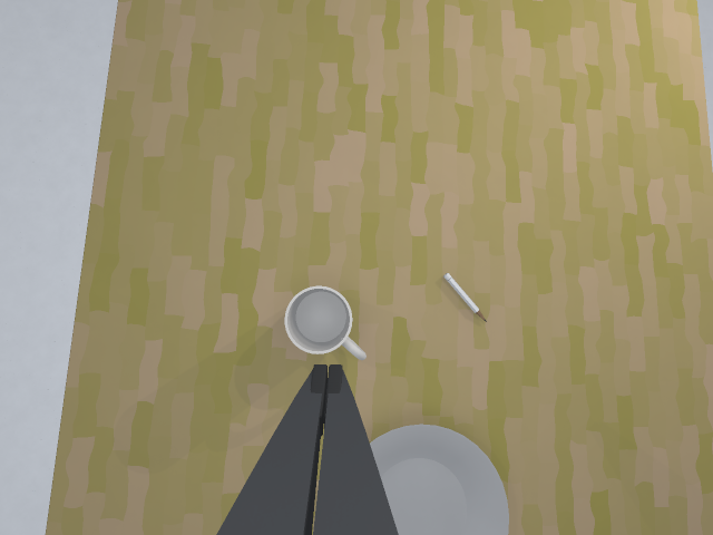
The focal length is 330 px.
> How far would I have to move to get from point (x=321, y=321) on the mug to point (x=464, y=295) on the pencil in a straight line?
20.3cm
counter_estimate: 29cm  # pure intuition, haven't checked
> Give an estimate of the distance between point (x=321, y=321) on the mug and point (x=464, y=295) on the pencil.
20.3cm
